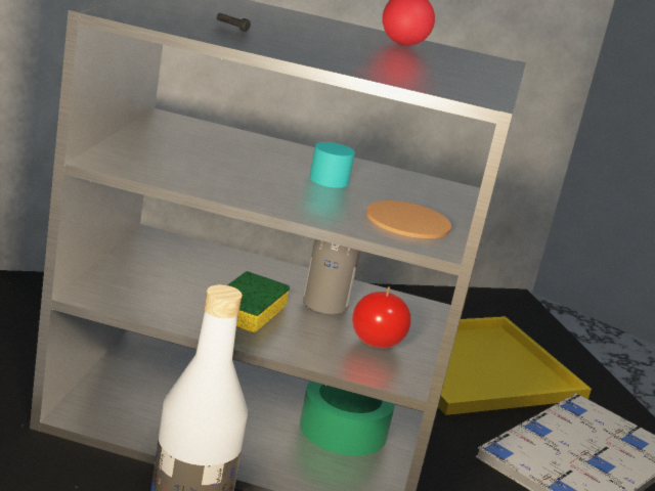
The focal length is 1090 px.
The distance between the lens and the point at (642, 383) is 3166 millimeters.
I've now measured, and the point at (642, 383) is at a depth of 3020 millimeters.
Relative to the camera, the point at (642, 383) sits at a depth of 3020 millimeters.
